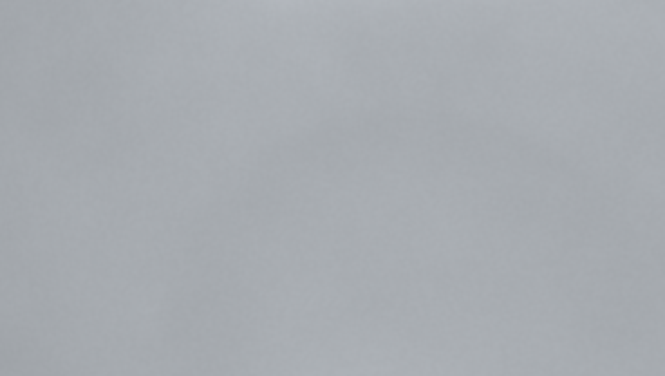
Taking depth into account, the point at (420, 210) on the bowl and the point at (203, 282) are 0.032 meters apart.
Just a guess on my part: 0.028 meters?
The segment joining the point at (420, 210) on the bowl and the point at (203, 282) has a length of 0.032 meters.
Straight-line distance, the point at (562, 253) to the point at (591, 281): 0.006 meters.
